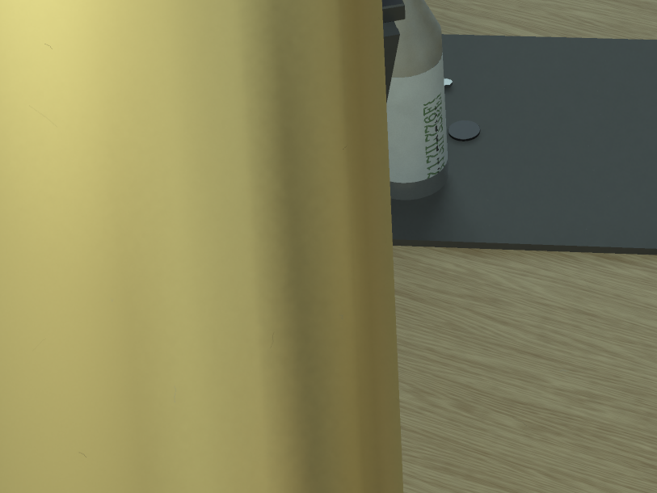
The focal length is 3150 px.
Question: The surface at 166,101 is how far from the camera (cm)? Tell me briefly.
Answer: Around 41 centimeters.

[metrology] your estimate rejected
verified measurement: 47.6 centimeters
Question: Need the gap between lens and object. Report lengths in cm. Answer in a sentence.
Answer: The depth is 47.6 centimeters.

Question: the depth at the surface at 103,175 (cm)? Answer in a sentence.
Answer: That's 47.8 centimeters.

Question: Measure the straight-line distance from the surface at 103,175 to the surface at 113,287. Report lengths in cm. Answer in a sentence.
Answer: It comes to 1.8 centimeters.

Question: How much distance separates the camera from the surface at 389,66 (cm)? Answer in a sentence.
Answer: It's 111.6 centimeters away.

